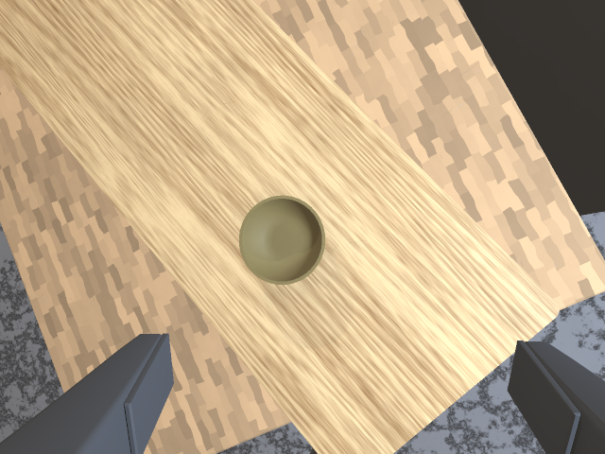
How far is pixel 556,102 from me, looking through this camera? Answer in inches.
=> 36.2 inches.
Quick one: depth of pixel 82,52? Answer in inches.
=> 19.5 inches.
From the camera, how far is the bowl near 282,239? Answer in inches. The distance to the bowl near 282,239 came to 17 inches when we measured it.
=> 17 inches.
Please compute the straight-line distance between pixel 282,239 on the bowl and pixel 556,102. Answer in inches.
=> 30.5 inches.
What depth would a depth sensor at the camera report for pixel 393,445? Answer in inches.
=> 16 inches.
